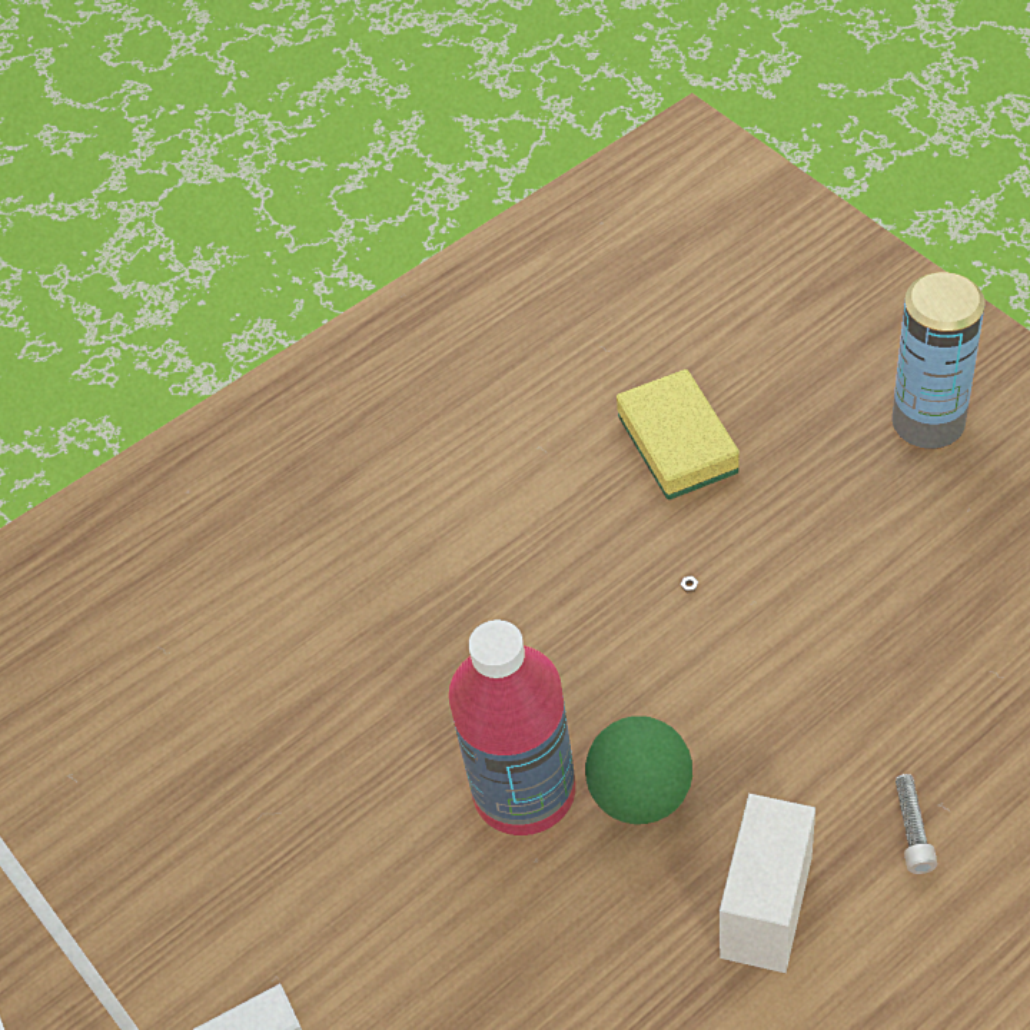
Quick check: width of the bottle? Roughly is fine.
The bottle: about 6 cm.
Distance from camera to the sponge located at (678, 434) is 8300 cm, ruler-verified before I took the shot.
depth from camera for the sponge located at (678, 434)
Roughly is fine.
That 8300 cm doesn't fit this picture. I'd estimate 129 cm.
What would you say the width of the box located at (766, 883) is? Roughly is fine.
Around 4 cm across.
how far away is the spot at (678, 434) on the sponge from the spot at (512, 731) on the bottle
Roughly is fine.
It comes to 33 cm.
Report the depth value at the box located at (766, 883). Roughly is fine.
Maybe 103 cm.
